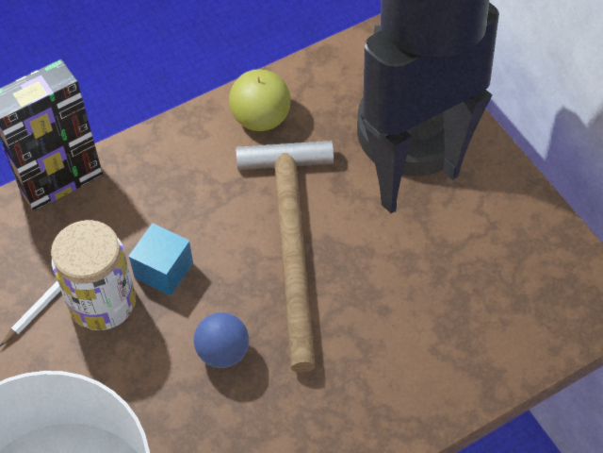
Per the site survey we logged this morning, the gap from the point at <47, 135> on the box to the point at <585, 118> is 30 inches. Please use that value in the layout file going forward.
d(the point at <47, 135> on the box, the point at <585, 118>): 30 inches.
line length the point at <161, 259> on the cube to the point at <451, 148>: 20.8 inches.
